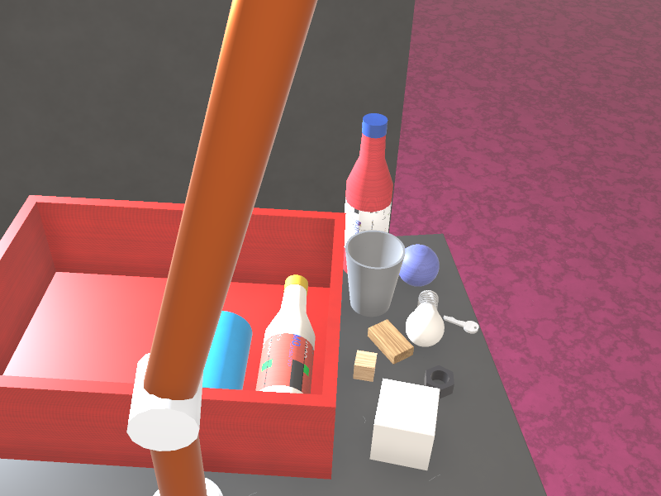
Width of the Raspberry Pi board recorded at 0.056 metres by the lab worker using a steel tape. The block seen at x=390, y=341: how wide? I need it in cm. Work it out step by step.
Depth ≈ 87.2 cm
Endpoints: (381, 350), (400, 332)
Apparent size = sqrt((400 - 381)^2 + (350 - 332)^2) = 26 px
Focal length ≈ 710 px
Real size = depth * apparent size / focal length = 87.2 * 26 / 710 = 3.2 cm
